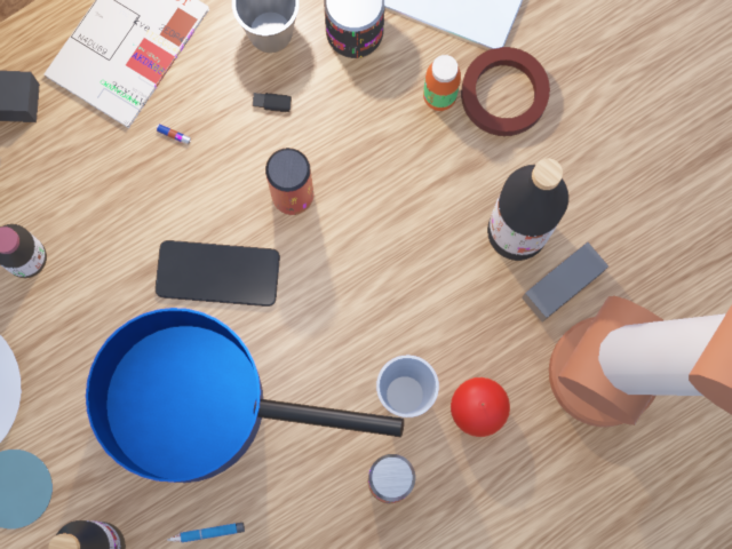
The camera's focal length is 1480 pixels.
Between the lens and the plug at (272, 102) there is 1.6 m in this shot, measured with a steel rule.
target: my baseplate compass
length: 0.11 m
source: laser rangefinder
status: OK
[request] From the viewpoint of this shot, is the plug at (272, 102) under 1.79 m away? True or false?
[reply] True
